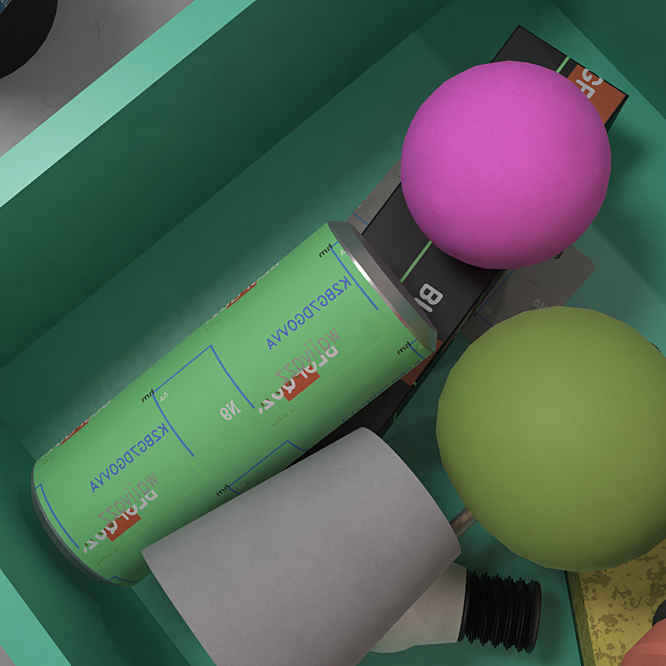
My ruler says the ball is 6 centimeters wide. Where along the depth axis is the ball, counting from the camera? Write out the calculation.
Physical size ≈ 6.0 cm (given)
Opposite edges: (401, 164), (611, 164)
Apparent size = 611 − 401 = 210 px
Focal length ≈ 1090 px
Distance = focal length × physical size / apparent size = 1090 × 6.0 / 210 = 31.1 cm
